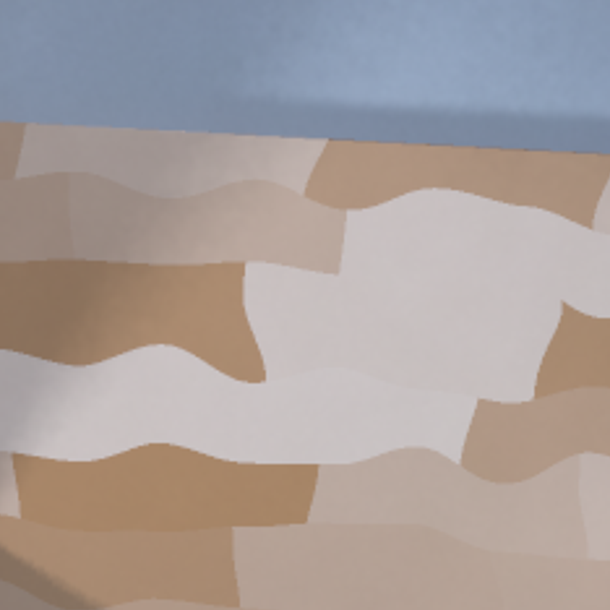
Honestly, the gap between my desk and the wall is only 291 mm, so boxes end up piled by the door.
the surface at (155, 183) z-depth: 112 mm
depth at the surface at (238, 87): 113 mm
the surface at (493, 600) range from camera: 121 mm
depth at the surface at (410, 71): 112 mm
